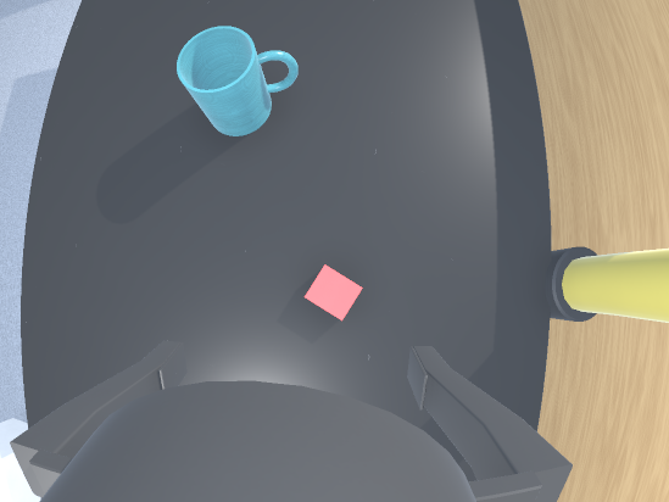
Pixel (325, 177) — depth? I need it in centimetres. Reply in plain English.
It's about 42.2 centimeters away.
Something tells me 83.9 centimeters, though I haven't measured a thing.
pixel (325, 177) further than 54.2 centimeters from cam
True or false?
False
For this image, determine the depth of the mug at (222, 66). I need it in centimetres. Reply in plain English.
Looks like 38.8 centimeters.
